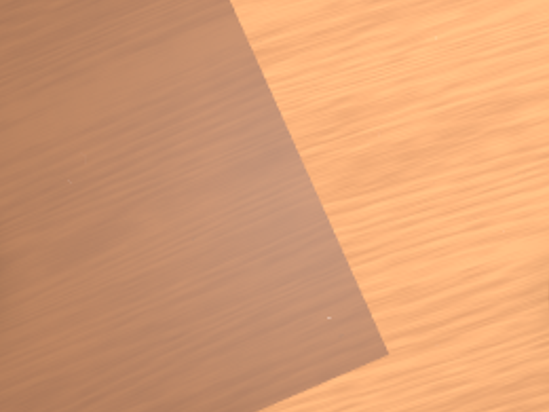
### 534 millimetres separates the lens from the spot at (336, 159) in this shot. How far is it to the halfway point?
That comes to 267 millimetres.

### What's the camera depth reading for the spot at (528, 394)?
The spot at (528, 394) is at a depth of 496 millimetres.

